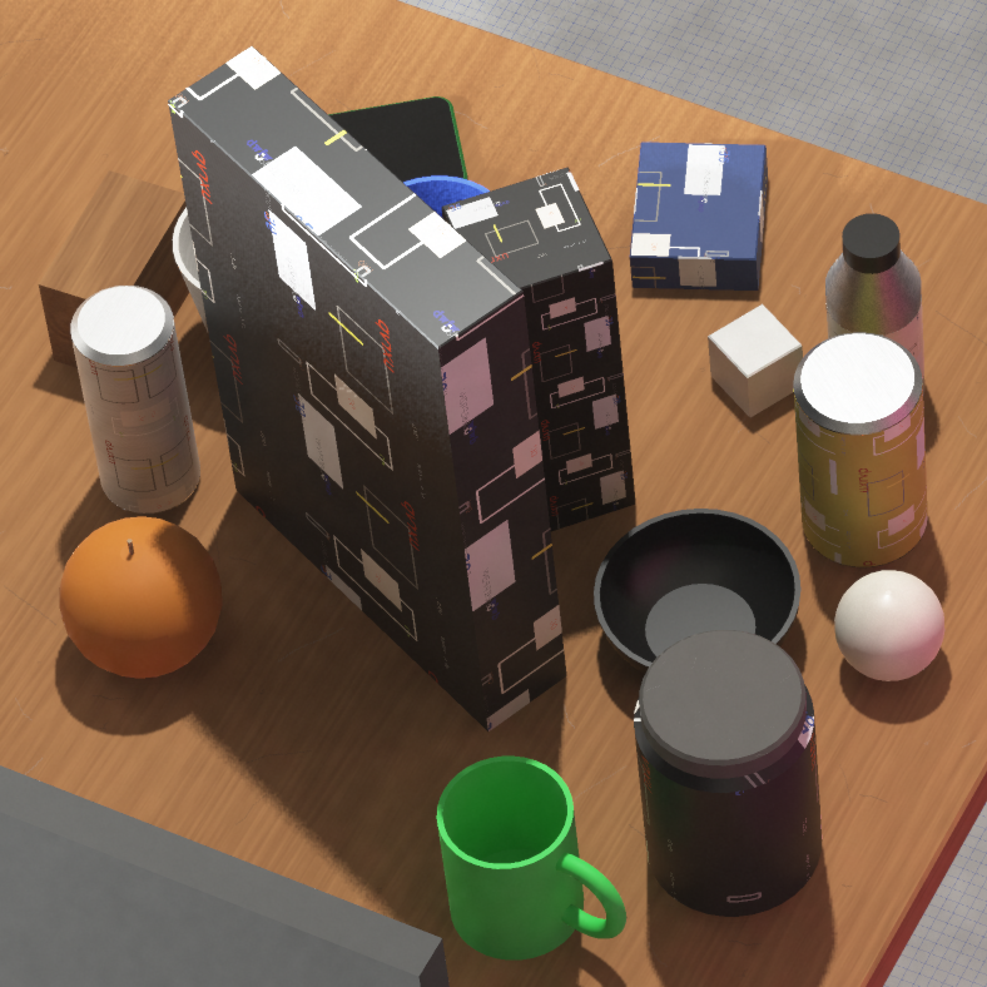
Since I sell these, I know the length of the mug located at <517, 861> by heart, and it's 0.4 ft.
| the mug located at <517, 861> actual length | 0.4 ft |
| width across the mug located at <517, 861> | 0.3 ft |
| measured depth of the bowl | 13.5 ft |
